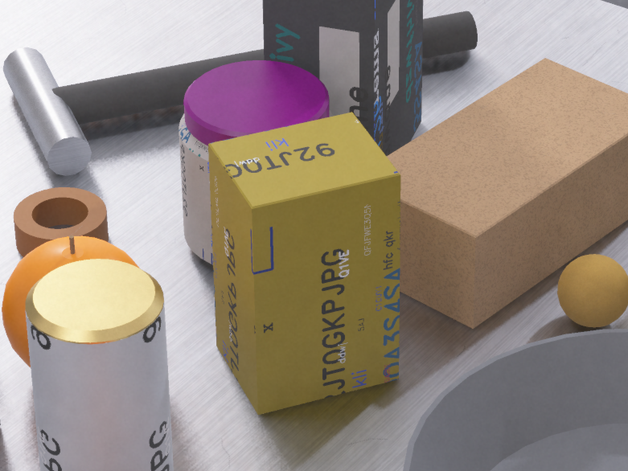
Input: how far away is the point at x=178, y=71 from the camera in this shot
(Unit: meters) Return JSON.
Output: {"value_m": 1.59}
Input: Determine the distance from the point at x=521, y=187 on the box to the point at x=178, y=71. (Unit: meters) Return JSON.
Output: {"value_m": 0.27}
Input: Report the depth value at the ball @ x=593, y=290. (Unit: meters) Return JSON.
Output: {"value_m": 1.39}
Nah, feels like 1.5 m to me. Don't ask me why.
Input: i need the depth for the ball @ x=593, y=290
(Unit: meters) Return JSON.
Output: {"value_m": 1.39}
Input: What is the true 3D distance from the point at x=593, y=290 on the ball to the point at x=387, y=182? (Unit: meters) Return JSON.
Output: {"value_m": 0.15}
